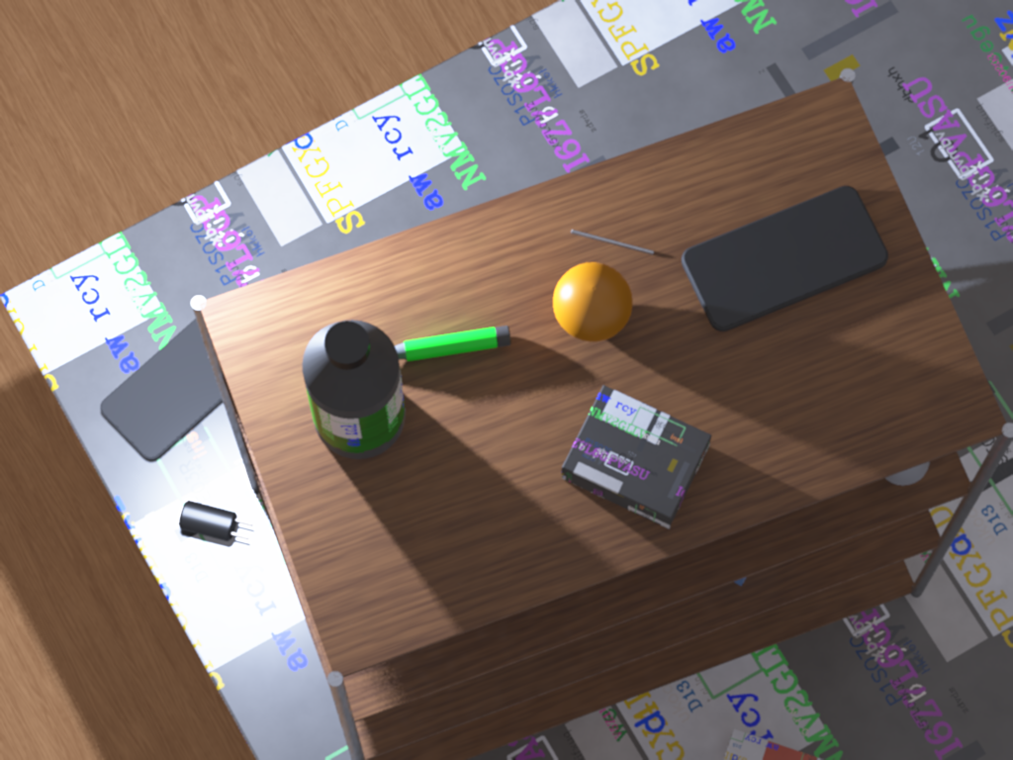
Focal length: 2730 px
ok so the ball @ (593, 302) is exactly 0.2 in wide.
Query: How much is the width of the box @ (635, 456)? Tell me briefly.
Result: Just about 0.3 feet.
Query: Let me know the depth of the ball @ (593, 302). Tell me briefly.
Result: 6.3 feet, roughly.
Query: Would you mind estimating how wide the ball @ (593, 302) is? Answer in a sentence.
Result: 0.2 in can't be right. It looks like about 0.2 feet.
